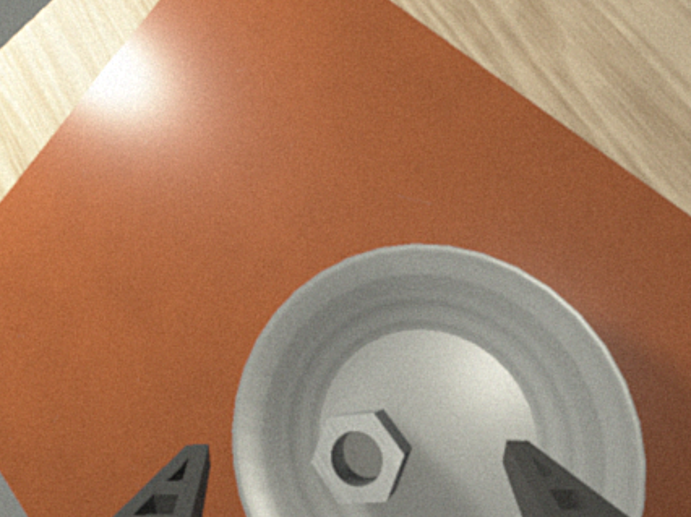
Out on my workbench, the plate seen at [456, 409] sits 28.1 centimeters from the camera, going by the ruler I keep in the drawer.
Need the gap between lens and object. 28.1 centimeters.
